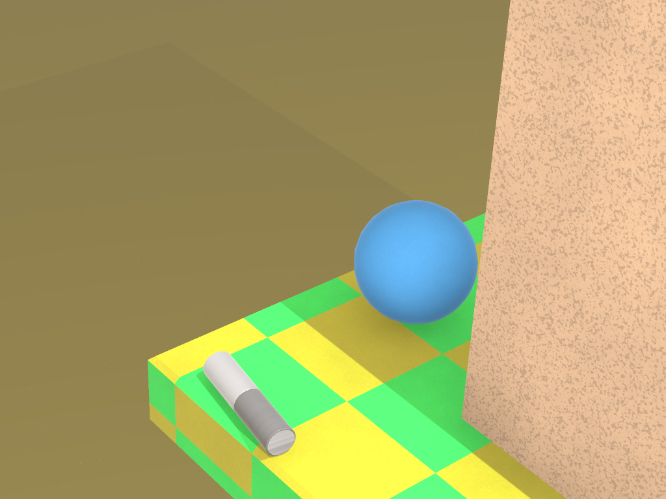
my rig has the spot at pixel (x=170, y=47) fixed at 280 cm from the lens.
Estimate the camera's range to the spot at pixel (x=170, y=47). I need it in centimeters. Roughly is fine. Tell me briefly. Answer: The camera is separated from the spot at pixel (x=170, y=47) by 280 cm.
